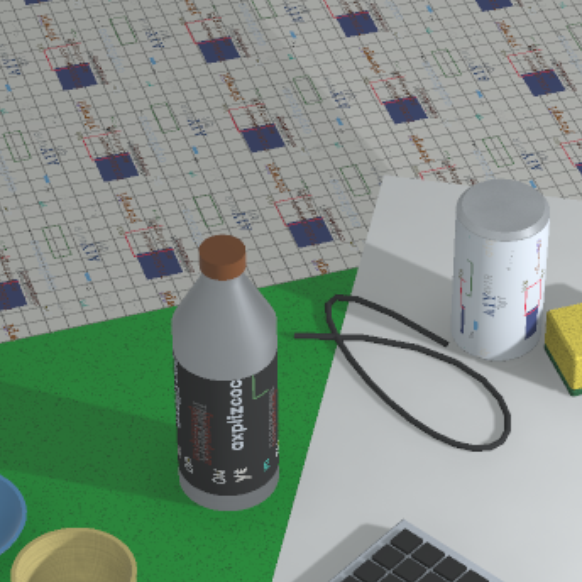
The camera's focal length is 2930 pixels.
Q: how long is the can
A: About 13 cm.
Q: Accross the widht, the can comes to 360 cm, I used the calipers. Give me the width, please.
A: That 360 cm doesn't fit this picture. I'd estimate 6 cm.
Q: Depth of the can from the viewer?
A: About 205 cm.
